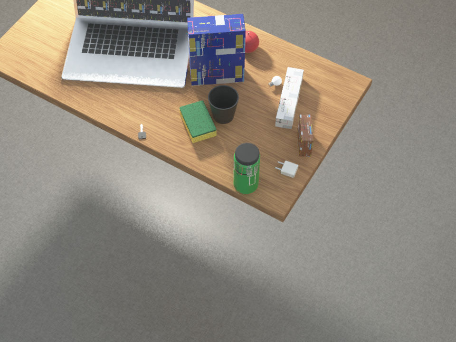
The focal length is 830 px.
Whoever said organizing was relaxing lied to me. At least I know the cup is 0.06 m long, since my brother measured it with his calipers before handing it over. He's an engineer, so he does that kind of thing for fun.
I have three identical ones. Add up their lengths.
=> 0.18 m
